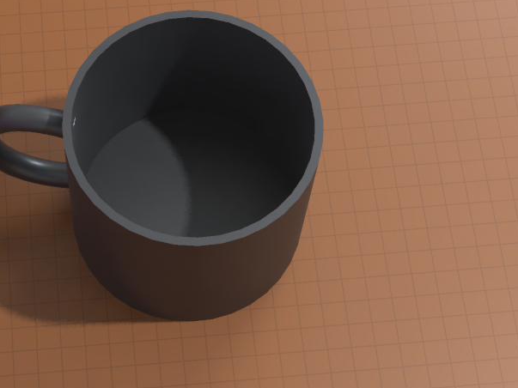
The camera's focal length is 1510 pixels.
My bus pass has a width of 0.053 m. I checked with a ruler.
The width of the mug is 0.109 m.
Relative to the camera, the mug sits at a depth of 0.605 m.
